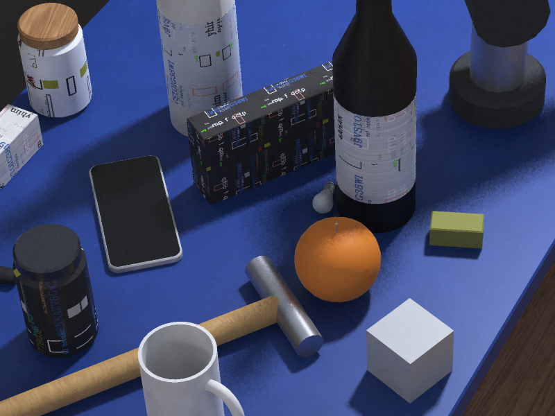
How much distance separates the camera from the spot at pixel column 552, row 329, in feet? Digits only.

8.2

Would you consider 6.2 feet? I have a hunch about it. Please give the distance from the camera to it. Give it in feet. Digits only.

8.2

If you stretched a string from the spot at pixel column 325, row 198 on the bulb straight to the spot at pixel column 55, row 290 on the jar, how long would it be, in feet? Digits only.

1

